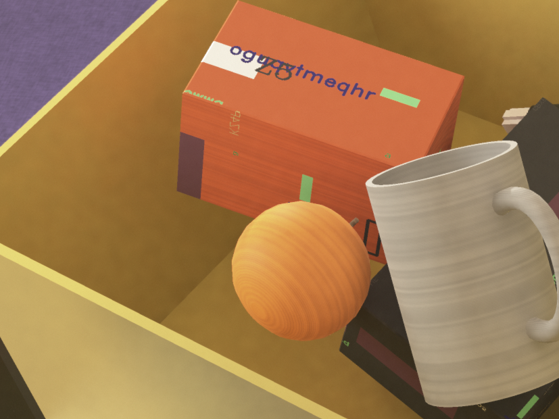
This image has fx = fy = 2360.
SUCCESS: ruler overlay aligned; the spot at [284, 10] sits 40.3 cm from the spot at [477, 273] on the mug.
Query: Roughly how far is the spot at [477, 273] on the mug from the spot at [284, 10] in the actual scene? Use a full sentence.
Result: The distance from the spot at [477, 273] on the mug to the spot at [284, 10] is 40.3 cm.
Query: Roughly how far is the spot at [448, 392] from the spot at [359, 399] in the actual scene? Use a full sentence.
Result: The segment joining the spot at [448, 392] and the spot at [359, 399] has a length of 22.3 cm.
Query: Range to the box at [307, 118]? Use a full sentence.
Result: The depth of the box at [307, 118] is 152.3 cm.
